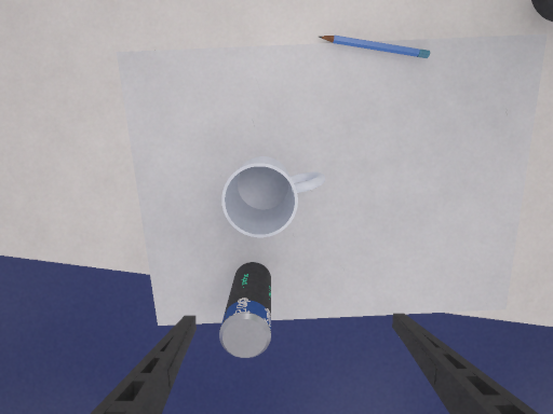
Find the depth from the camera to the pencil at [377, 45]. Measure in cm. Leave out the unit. 35.2
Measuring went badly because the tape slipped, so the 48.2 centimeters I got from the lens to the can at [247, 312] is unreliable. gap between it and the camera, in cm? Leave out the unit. 29.6
